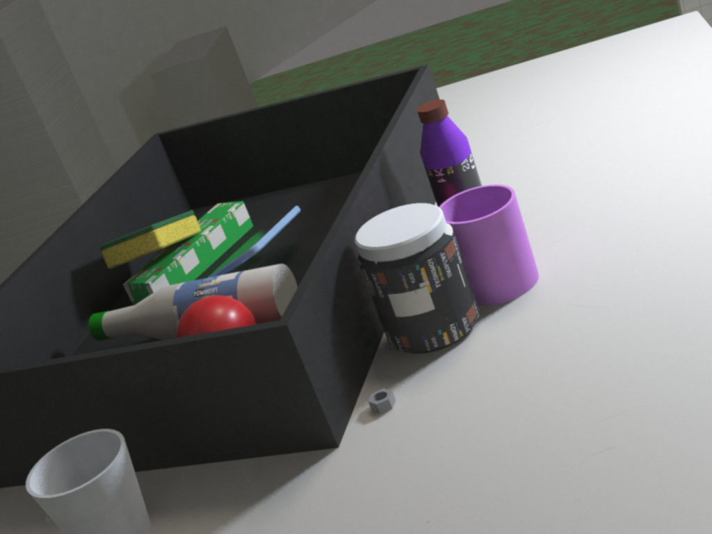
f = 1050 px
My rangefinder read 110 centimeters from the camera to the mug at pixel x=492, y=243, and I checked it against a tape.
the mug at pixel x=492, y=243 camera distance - 110 centimeters
